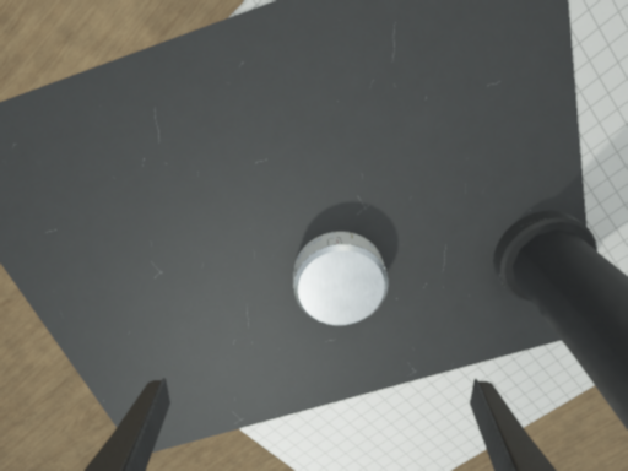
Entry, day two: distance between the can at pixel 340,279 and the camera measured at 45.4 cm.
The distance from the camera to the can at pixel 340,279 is 45.4 cm.
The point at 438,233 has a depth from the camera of 48 cm.
